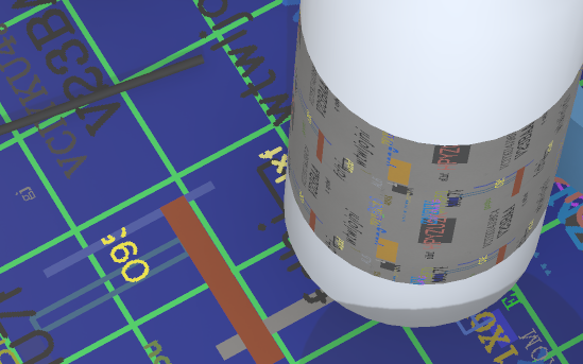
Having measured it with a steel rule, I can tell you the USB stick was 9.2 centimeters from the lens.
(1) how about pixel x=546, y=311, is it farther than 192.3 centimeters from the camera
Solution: No
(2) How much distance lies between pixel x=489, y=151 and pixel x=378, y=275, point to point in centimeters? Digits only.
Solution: 10.9
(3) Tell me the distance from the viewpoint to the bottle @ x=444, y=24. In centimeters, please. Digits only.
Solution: 104.2
